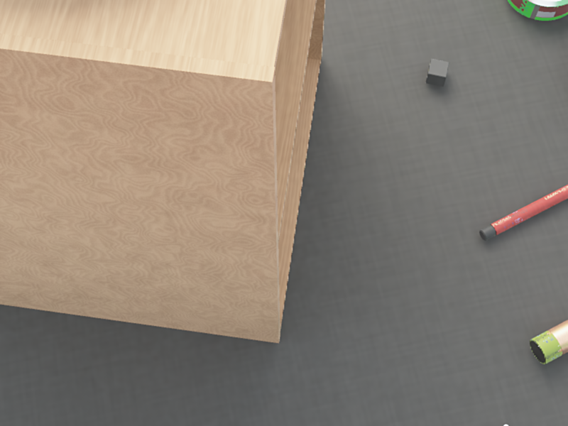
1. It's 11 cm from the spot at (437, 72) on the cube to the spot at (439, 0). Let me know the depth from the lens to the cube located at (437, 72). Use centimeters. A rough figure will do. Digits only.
98
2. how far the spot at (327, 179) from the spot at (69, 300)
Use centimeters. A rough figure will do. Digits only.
29
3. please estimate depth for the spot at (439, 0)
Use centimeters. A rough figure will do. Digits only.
104
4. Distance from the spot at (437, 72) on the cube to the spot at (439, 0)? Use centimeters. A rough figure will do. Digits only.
11
